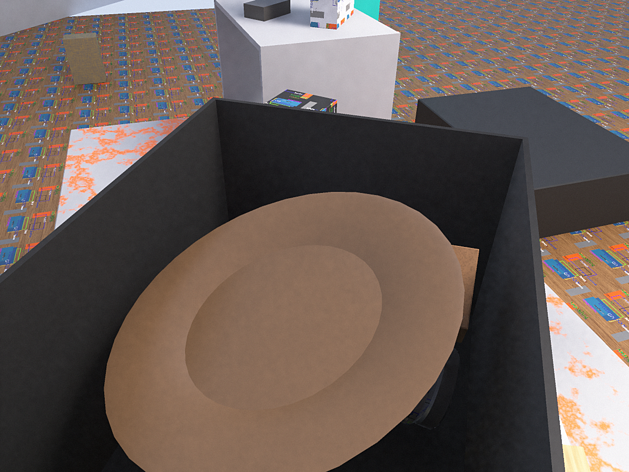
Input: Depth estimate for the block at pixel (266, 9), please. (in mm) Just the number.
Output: 730
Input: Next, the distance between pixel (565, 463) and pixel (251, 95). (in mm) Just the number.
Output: 785
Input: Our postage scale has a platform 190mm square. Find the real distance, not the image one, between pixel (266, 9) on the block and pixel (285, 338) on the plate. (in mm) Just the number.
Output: 569
